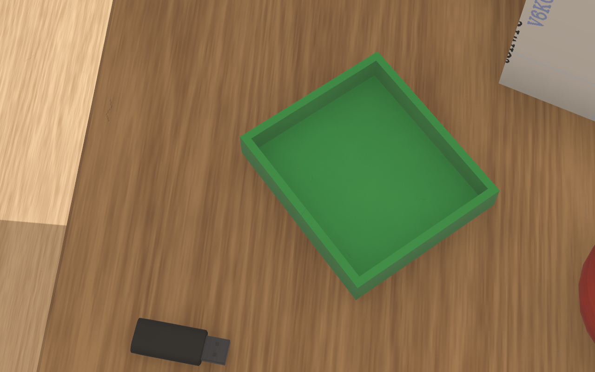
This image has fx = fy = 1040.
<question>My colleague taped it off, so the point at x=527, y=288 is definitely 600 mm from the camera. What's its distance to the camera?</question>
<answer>That's given as 600 mm.</answer>
